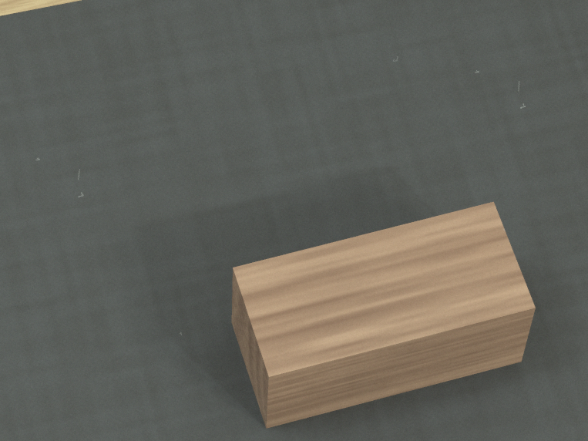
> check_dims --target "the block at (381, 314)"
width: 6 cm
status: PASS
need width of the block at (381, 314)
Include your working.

Real size = 6.0 cm (given)
No estimate is needed, so the answer is 6.0 cm.
